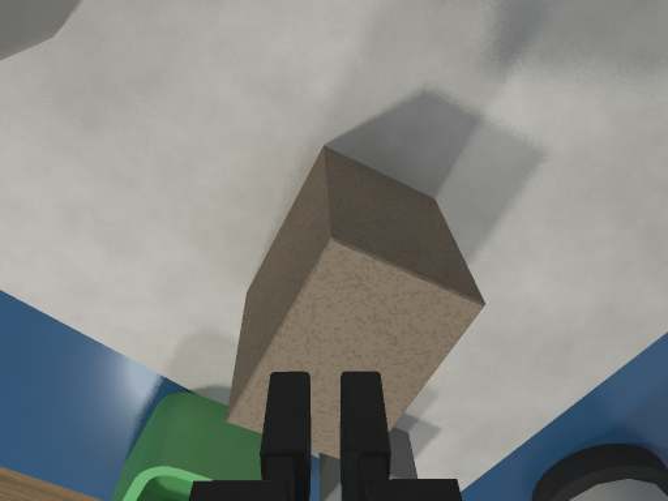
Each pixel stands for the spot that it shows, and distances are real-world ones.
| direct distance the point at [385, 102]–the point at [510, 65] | 0.056 metres |
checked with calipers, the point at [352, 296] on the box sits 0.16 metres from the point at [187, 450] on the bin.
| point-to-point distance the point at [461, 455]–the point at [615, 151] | 0.21 metres |
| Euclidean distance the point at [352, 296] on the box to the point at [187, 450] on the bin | 0.16 metres |
